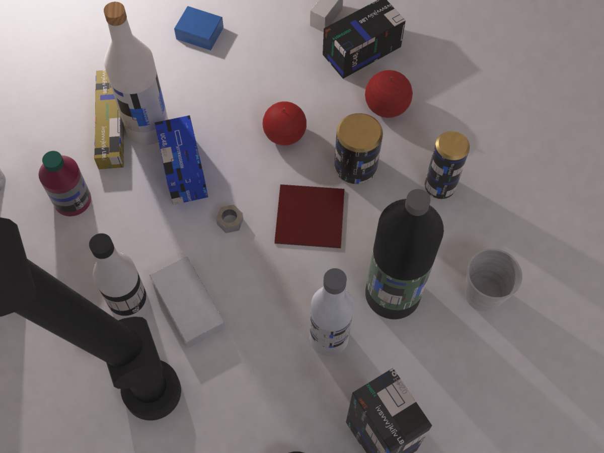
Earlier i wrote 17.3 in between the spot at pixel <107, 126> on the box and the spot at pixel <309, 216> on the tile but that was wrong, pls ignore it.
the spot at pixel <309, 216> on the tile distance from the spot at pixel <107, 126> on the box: 14.9 in
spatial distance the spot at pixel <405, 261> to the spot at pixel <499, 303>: 9.1 in
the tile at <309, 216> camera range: 54.4 in
